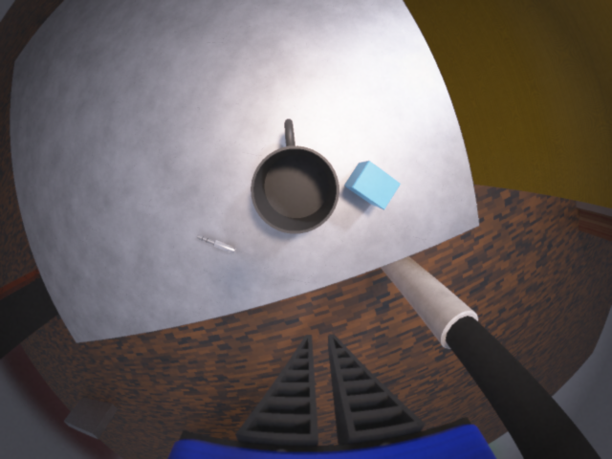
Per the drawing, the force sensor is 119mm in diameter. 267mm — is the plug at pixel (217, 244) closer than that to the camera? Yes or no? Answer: no
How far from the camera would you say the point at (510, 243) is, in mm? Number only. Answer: 1060
